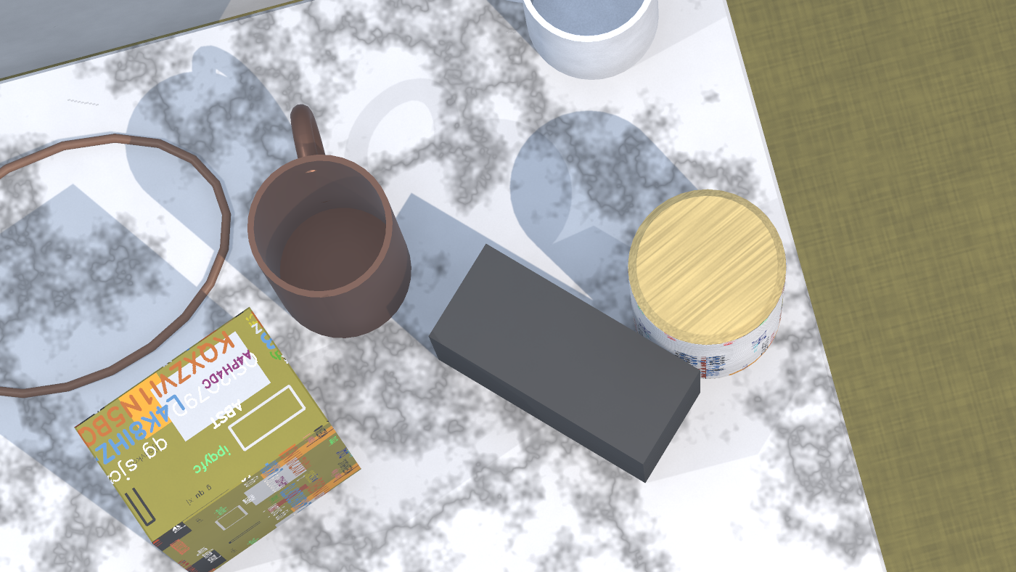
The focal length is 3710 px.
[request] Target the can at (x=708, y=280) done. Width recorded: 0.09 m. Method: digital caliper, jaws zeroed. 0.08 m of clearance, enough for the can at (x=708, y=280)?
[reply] No.
